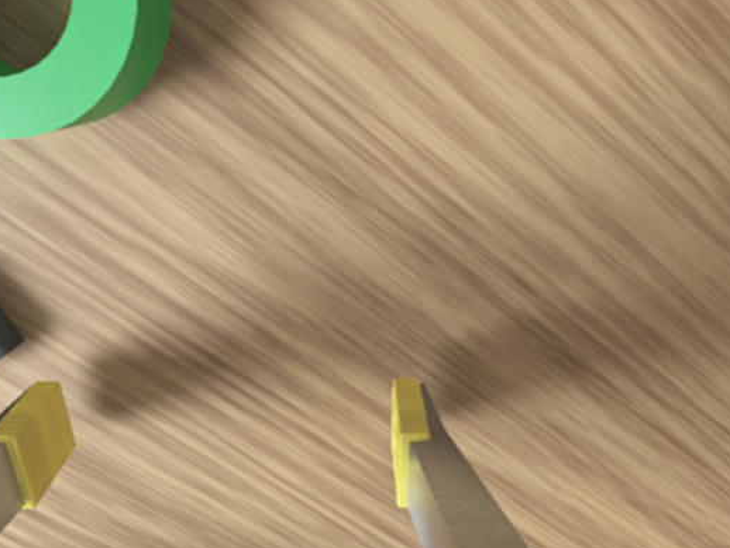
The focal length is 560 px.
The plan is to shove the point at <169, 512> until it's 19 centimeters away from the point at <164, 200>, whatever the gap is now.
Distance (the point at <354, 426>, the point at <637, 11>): 11 centimeters
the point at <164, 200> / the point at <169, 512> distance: 9 centimeters
